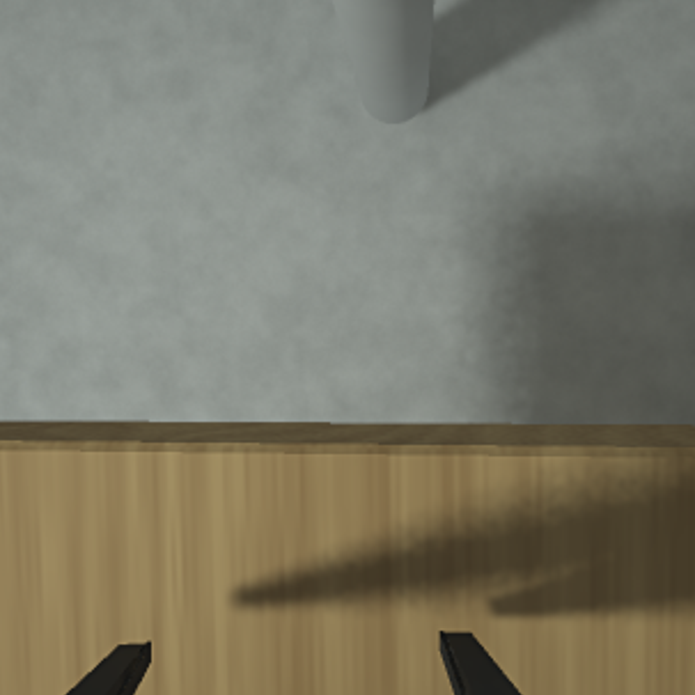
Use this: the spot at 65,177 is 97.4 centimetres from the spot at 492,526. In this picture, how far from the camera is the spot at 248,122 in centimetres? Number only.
96.6
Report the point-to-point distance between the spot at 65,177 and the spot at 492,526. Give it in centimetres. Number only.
97.4
